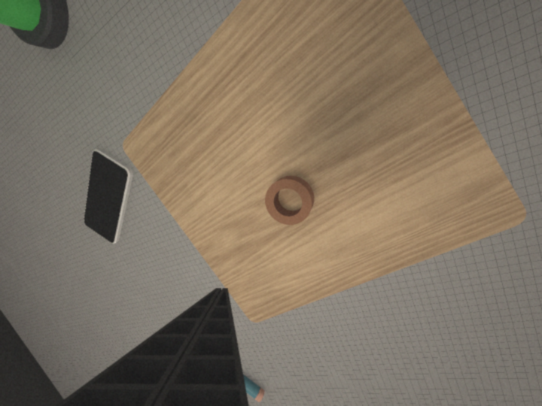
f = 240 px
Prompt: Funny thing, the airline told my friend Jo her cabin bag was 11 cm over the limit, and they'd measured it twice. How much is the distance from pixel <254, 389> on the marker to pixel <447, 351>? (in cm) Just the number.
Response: 28.8

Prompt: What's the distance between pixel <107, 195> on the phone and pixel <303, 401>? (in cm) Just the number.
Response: 44.2

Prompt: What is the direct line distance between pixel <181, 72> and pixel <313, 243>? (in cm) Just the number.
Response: 25.1

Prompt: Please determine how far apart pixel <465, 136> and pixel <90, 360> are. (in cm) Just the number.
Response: 80.4

